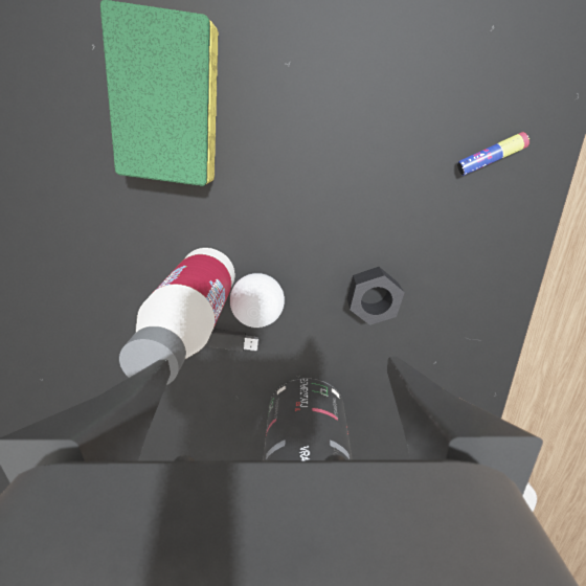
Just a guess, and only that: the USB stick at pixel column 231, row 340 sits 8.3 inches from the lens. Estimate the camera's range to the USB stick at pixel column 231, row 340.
~12 inches
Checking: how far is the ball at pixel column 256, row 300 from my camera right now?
~10 inches
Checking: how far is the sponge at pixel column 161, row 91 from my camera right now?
~8.2 inches
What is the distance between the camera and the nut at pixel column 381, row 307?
~11.3 inches
